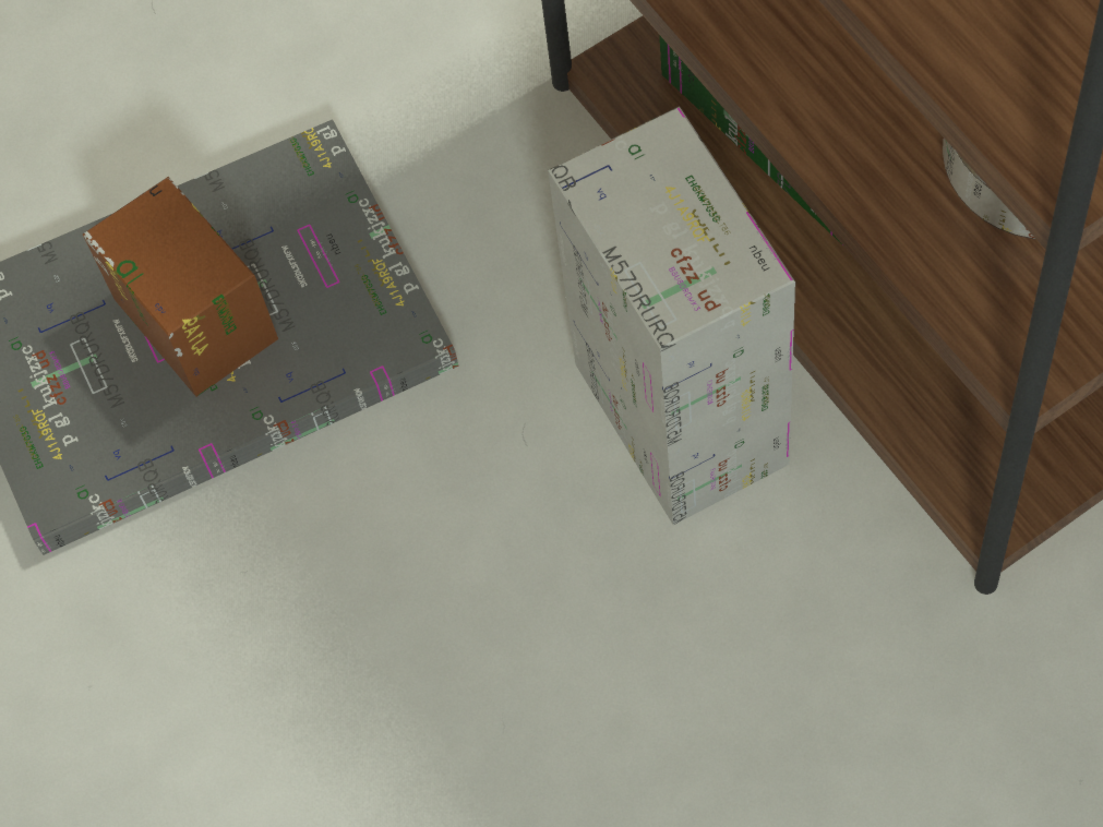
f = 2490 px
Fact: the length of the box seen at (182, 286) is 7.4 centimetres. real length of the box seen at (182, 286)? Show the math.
Actual size = 7.4 cm (as stated)
There's nothing to calculate: the length is 7.4 cm.
